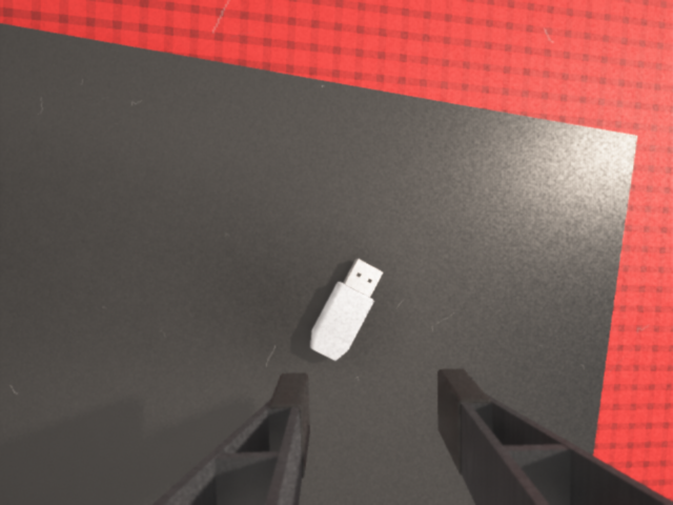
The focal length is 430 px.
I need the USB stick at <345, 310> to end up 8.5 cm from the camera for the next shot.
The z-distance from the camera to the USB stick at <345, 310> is 17.5 cm.
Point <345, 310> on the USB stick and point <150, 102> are 11.3 cm apart.
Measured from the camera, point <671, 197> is 20.7 cm away.
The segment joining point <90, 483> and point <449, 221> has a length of 18.3 cm.
